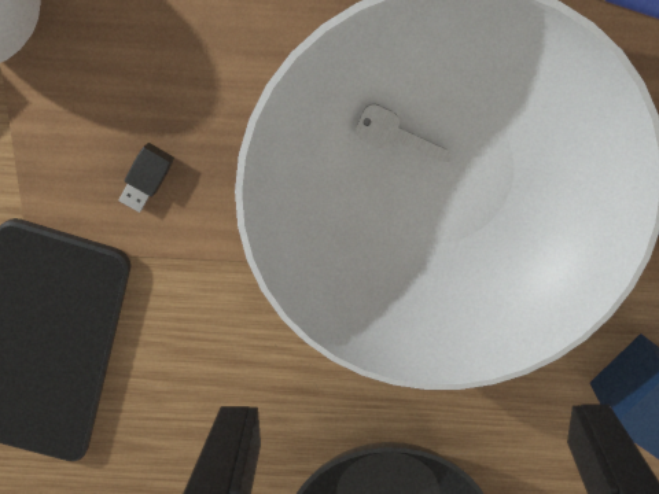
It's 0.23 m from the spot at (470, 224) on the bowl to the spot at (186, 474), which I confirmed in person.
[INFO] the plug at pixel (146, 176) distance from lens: 0.346 m
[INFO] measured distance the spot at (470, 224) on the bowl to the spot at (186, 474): 0.23 m
